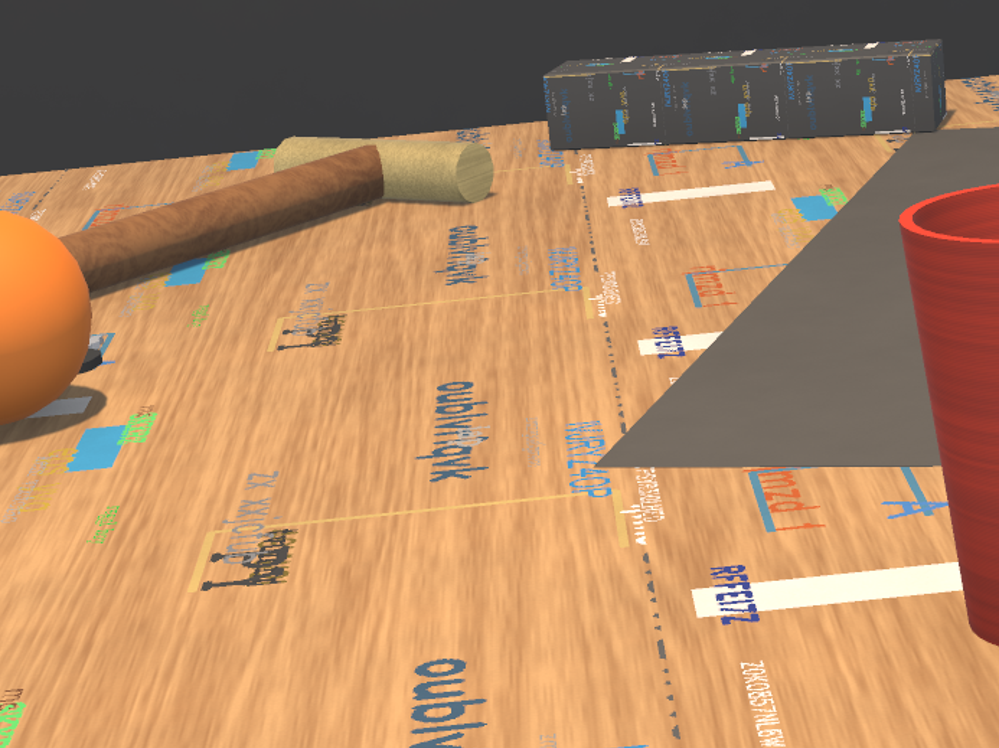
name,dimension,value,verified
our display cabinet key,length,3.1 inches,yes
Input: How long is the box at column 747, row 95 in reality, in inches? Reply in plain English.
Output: Estimated 7.6 inches.
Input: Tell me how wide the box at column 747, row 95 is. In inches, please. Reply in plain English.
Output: It's about 1.7 inches across.
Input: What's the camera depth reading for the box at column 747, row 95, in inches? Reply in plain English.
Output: That's 50.3 inches.
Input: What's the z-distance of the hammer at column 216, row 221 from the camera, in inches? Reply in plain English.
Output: That's 44.6 inches.
